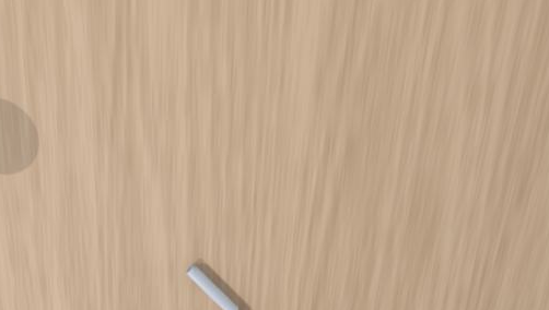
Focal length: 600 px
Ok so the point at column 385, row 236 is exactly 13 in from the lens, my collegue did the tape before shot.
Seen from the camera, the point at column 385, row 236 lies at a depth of 13 in.
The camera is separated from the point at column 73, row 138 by 12.4 in.
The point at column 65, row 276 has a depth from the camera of 13.8 in.
